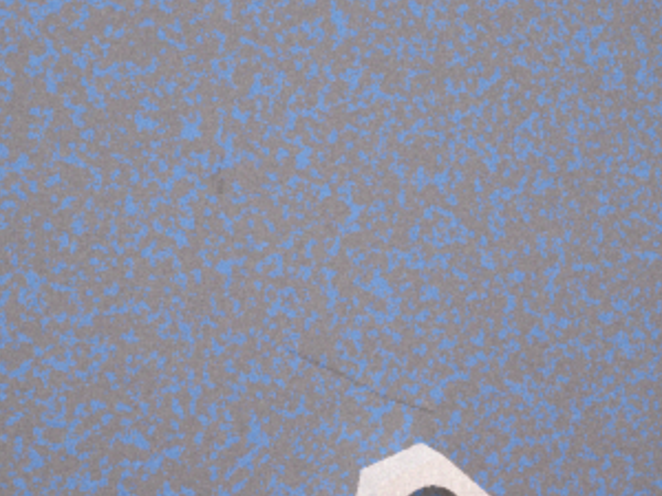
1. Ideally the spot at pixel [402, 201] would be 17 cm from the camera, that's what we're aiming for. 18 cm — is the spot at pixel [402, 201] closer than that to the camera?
No
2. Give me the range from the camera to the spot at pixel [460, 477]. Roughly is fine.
21 cm
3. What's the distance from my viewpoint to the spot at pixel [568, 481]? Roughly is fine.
24 cm
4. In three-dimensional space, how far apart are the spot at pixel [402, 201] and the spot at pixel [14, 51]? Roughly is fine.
9 cm
